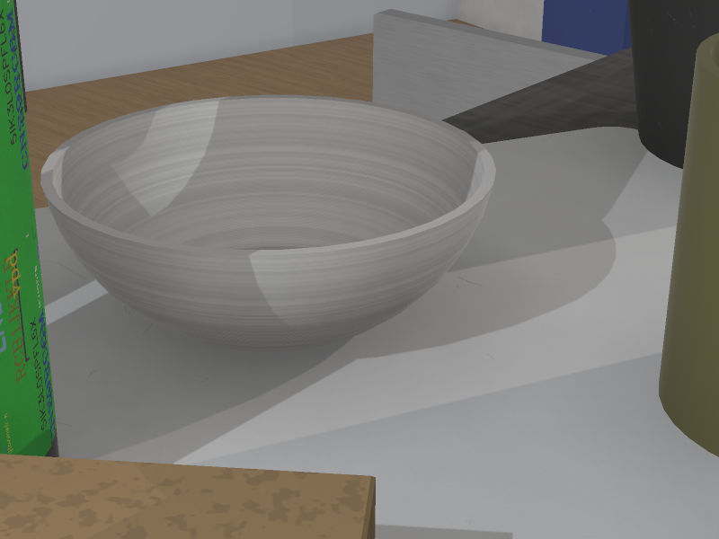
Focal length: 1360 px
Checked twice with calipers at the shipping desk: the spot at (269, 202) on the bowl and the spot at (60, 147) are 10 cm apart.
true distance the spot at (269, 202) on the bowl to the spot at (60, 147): 10 cm
